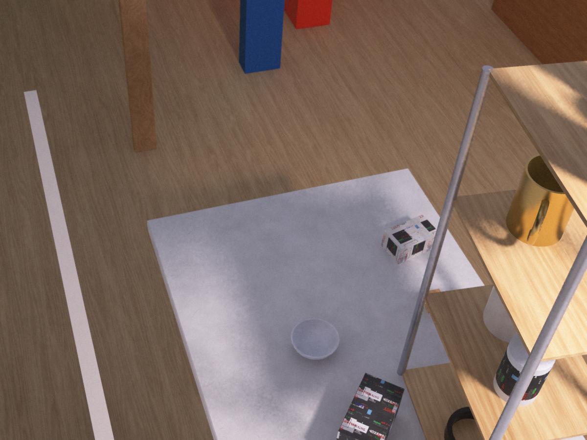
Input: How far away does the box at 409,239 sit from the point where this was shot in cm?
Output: 156.5 centimeters
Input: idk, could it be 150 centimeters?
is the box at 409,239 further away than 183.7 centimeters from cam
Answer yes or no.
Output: no
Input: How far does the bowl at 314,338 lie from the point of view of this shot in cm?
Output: 143.7 centimeters
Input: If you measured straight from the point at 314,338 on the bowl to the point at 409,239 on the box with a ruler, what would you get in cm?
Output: 28.6 centimeters
